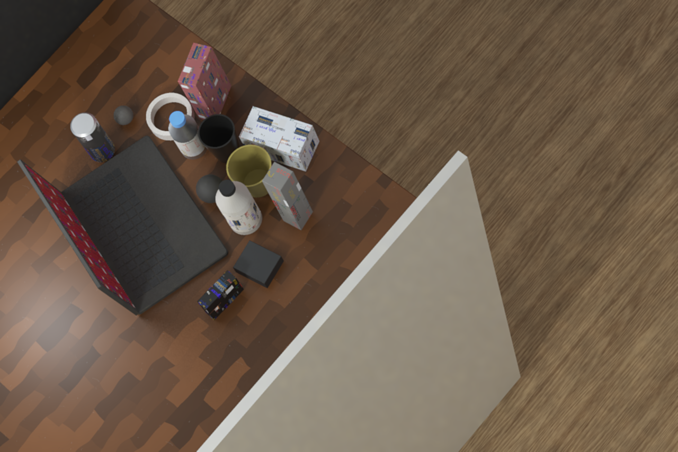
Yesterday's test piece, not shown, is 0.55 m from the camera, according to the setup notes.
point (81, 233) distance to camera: 3.28 m
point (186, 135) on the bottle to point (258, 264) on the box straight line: 0.29 m
